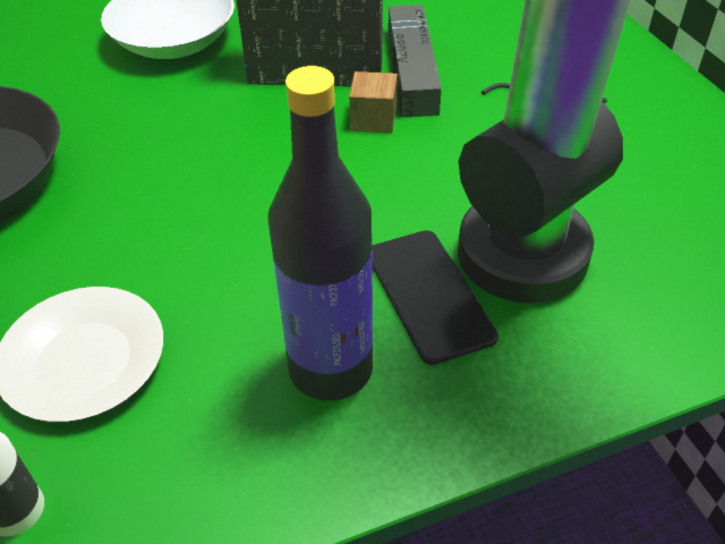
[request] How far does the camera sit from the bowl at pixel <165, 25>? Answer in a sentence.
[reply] Relative to the camera, the bowl at pixel <165, 25> sits at a depth of 44.2 inches.
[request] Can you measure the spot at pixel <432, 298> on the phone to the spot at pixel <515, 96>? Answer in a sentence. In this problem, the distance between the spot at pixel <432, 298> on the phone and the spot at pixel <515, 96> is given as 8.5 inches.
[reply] The Euclidean distance from the spot at pixel <432, 298> on the phone to the spot at pixel <515, 96> measures 8.5 inches.
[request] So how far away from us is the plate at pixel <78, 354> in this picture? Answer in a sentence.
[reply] The distance between the lens and the plate at pixel <78, 354> is 30.1 inches.
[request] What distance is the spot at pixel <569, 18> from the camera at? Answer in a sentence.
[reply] The range from the camera to the spot at pixel <569, 18> is 23.7 inches.
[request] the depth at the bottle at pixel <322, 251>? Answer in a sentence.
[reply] Relative to the camera, the bottle at pixel <322, 251> sits at a depth of 23.2 inches.
